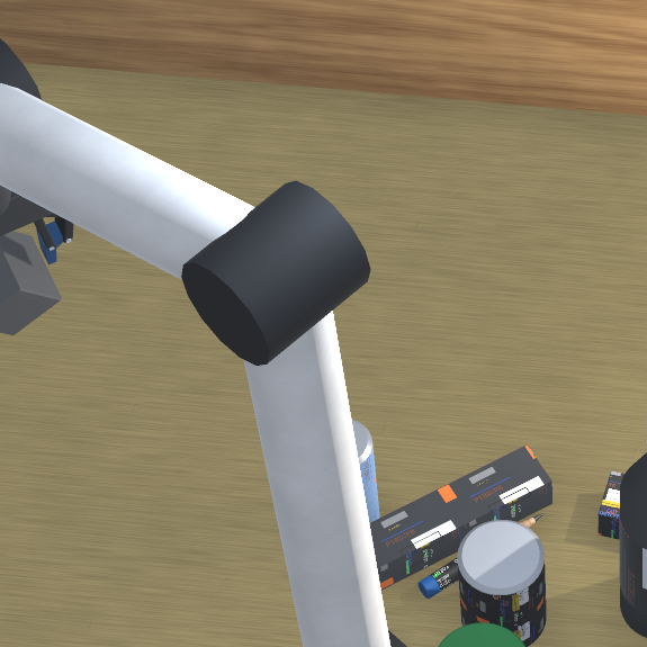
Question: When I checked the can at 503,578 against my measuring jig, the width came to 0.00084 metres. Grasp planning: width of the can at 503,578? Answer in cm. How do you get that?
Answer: 0.00084 metres can't be right, so I'll go by the picture.
Depth ~ 338.0 cm
Edges: (459, 585), (544, 582)
Size in the image = sqrt((544 - 459)**2 + (585 - 582)**2) = 85 px
Focal length ~ 4000 px
True size = depth * size in the image / focal length = 338.0 * 85 / 4000 = 7.2 cm
